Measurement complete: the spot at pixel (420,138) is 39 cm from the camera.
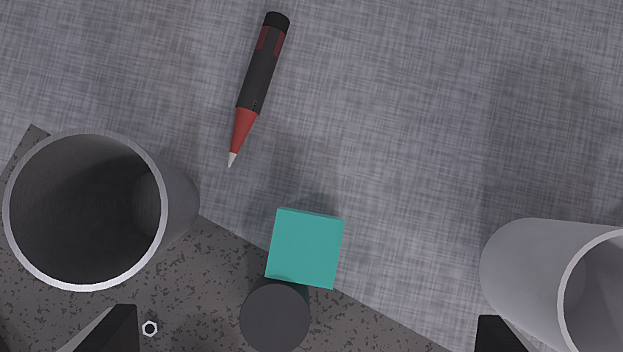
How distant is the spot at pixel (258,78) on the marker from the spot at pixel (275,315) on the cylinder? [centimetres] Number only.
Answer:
20.7
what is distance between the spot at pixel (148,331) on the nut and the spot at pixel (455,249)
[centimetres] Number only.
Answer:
30
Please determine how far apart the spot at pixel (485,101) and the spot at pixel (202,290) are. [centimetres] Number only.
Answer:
32.9
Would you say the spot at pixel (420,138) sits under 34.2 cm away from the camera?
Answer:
Nope.
